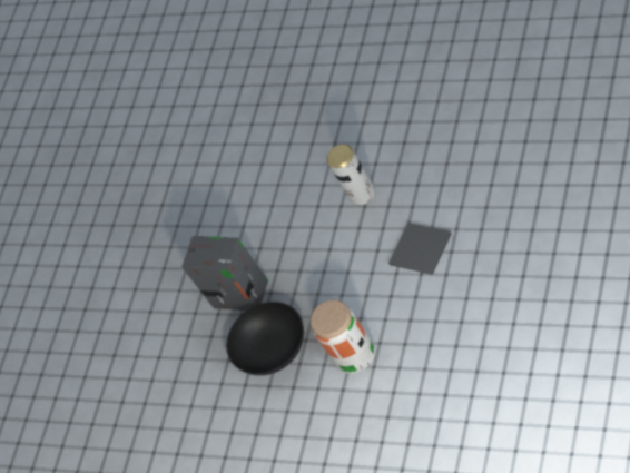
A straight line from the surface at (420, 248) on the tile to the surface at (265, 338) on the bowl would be 0.3 m long.
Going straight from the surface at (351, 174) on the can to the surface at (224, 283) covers 0.3 m.
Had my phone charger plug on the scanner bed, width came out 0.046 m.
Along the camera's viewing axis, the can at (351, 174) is 3.4 m out.
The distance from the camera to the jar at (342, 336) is 3.2 m.
